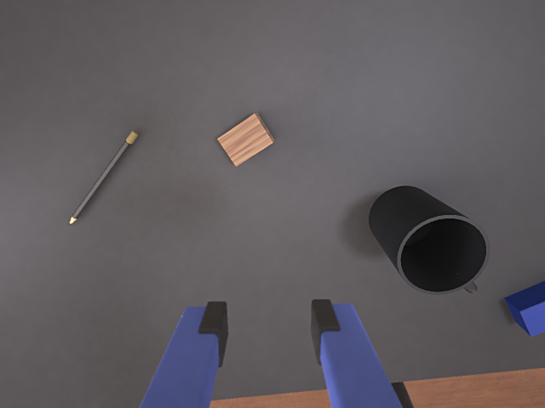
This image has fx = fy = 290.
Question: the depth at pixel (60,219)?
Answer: 362 millimetres

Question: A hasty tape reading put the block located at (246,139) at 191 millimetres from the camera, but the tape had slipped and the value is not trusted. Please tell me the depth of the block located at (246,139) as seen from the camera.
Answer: 294 millimetres

